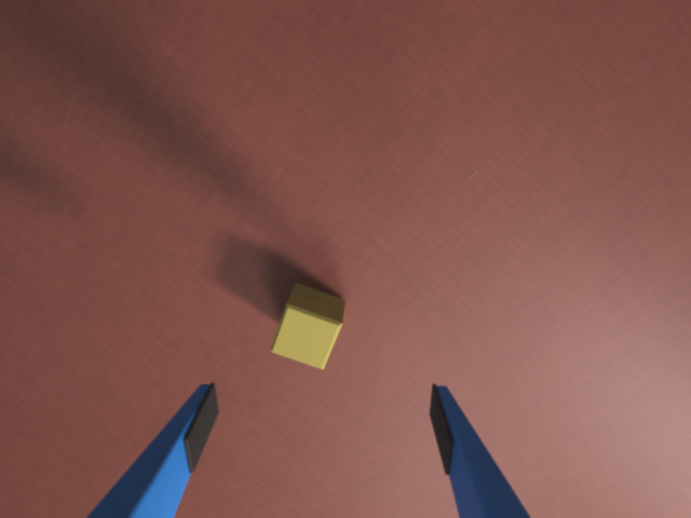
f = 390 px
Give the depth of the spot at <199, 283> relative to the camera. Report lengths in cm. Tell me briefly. Roughly 22.9 centimeters.
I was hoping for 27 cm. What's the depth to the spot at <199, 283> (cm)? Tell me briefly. Somewhere near 22.9 centimeters.
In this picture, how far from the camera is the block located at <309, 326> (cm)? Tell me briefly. Depth: 20.1 centimeters.
